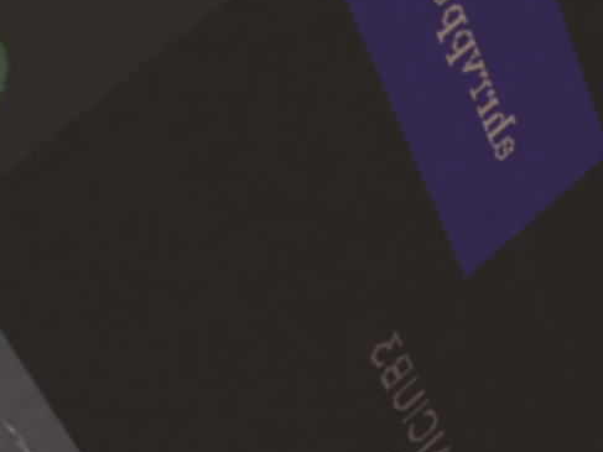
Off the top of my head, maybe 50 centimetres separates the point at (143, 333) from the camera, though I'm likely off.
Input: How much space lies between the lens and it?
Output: 17 centimetres.
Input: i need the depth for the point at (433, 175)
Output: 19 centimetres.
